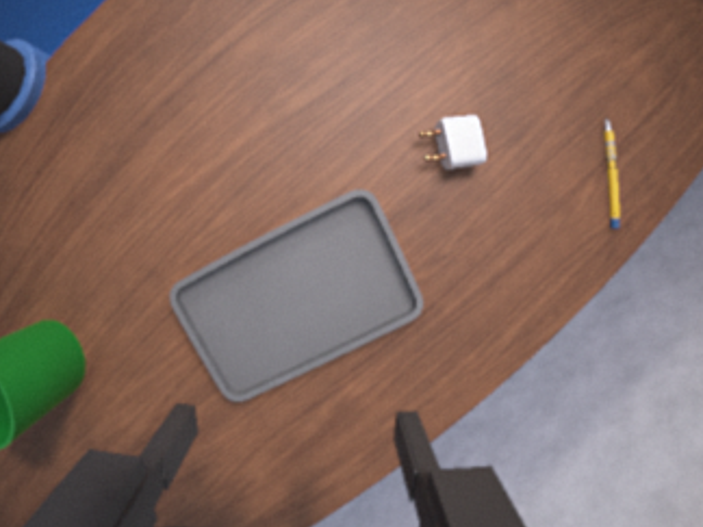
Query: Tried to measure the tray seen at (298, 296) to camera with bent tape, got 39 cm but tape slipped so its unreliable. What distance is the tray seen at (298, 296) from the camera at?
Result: Approx. 31.7 cm
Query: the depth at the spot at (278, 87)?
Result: Approx. 30.2 cm
